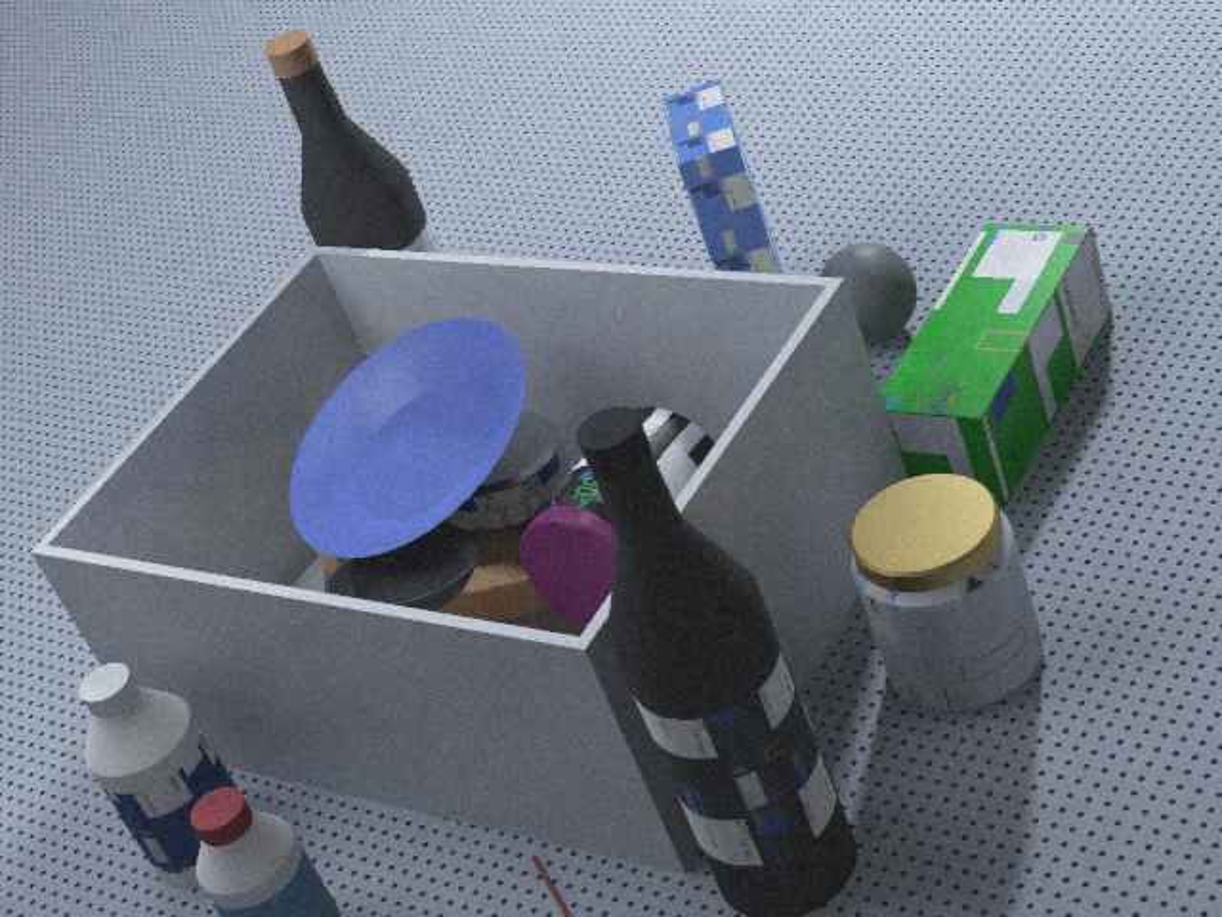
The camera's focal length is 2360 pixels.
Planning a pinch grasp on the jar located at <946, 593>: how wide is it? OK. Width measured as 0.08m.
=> I'll go with the given 0.08m.
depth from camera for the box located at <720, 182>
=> 1.41m.
